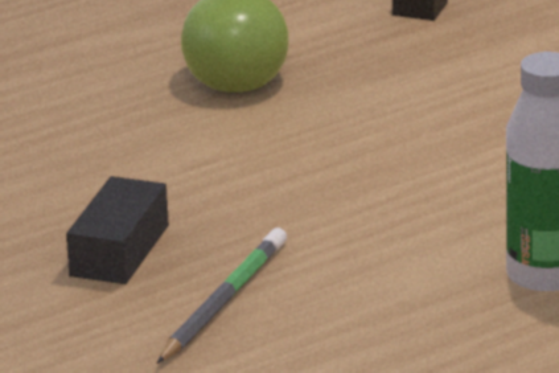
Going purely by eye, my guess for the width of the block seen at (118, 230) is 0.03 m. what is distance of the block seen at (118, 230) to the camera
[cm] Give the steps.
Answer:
Real size: about 4.4 cm
Opposite edges: (86, 206), (148, 252)
Size in pixels = sqrt((148 - 86)^2 + (252 - 206)^2) = 77 px
Focal length: about 3030 px
Distance = focal length * real size / size in pixels = 3030 * 4.4 / 77 = 173.1 cm
